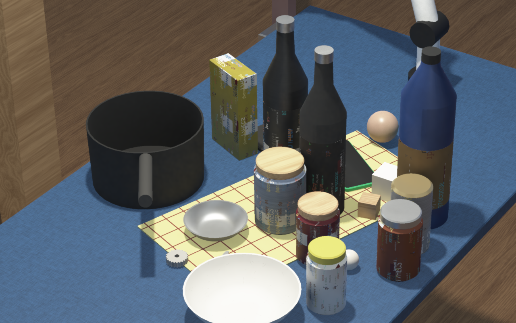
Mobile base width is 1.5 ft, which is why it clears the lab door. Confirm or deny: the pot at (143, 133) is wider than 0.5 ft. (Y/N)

Y

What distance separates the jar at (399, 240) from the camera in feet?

around 7.4 ft

